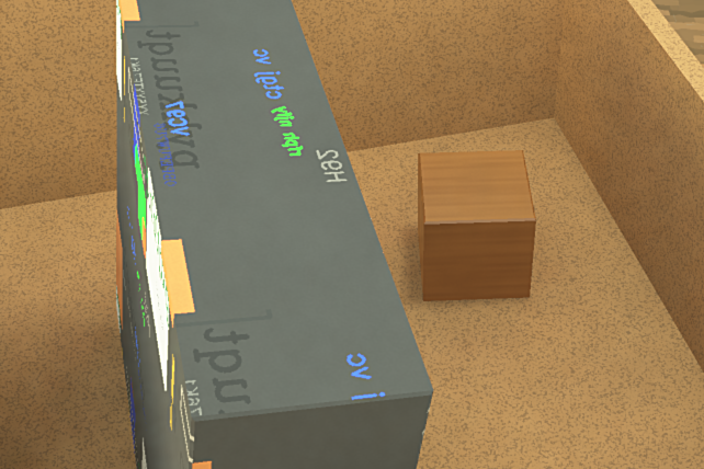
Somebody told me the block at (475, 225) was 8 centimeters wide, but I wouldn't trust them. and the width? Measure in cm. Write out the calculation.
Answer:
Depth ≈ 54.7 cm
Edges: (418, 227), (535, 223)
Size in pixels = sqrt((535 - 418)^2 + (227 - 223)^2) = 117 px
Focal length ≈ 1260 px
Physical size = depth * size in pixels / focal length = 54.7 * 117 / 1260 = 5.1 cm
